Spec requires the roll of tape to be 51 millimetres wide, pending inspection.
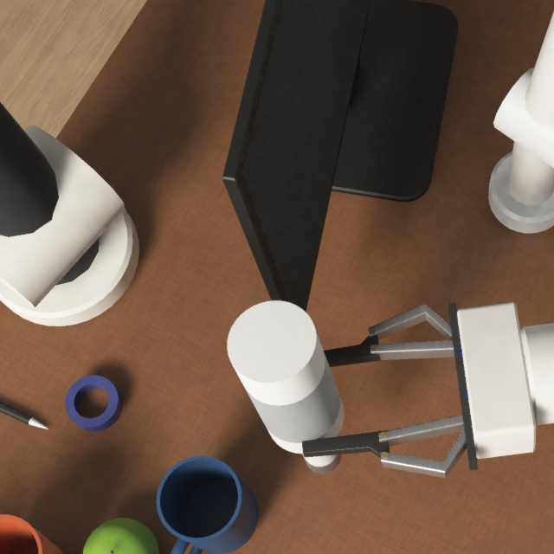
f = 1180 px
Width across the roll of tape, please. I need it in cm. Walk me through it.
Depth ≈ 107.6 cm
Endpoints: (74, 383), (114, 423)
Size in the image = √((114 - 74)² + (423 - 383)²) = 57 px
Physical size = depth × size in the image / focal length = 107.6 × 57 / 1180 = 5.2 cm
